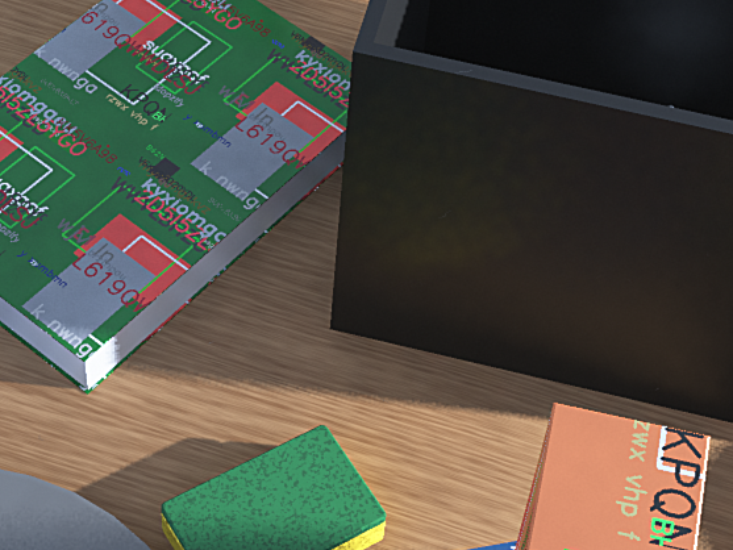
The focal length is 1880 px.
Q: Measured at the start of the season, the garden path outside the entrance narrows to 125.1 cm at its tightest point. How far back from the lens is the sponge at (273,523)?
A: About 91.4 cm.
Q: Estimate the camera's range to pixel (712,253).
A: About 88.6 cm.
